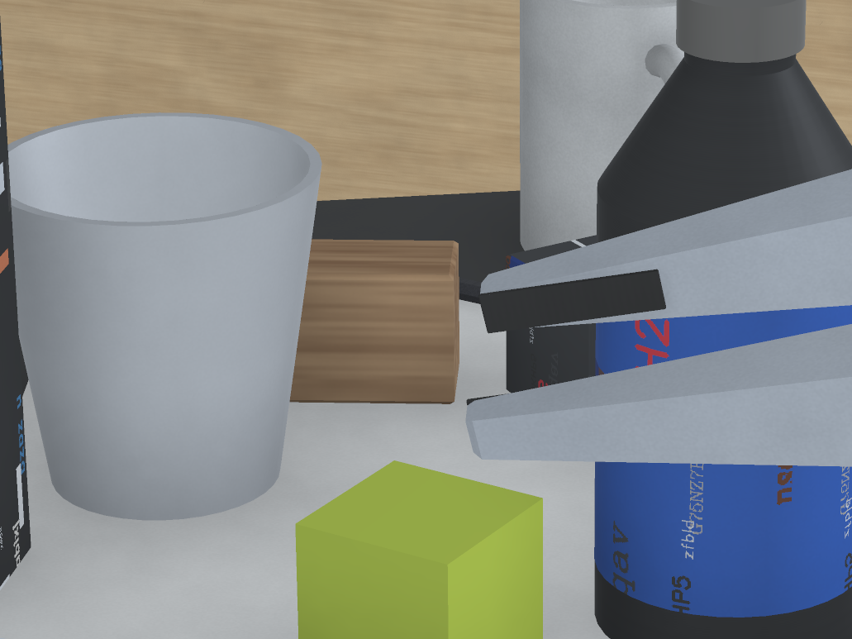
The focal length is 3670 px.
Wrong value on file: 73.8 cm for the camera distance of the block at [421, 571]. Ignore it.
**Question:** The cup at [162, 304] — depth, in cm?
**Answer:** 92.5 cm

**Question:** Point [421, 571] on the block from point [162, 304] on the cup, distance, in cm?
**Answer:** 12.4 cm

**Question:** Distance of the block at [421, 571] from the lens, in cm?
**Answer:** 84.1 cm

